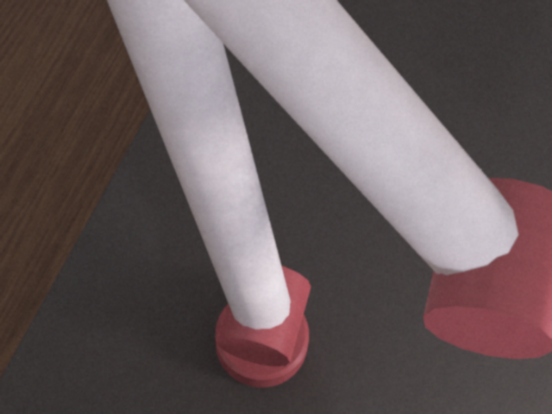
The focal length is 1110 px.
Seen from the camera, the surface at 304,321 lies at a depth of 106 centimetres.
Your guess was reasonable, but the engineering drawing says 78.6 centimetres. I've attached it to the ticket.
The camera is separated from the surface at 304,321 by 78.6 centimetres.
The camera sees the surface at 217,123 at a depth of 48.7 centimetres.
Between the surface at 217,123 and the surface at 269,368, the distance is 32 centimetres.
